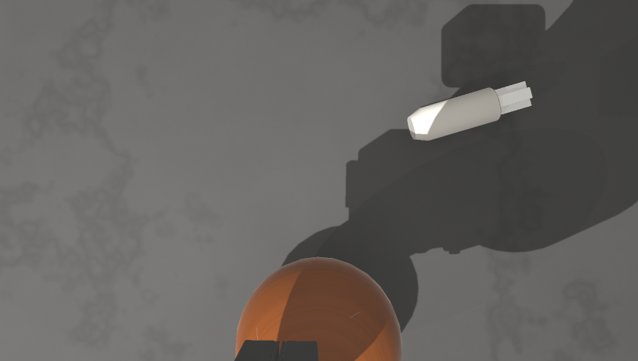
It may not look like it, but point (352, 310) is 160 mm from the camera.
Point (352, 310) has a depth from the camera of 160 mm.
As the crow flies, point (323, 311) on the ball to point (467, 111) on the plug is 143 mm.
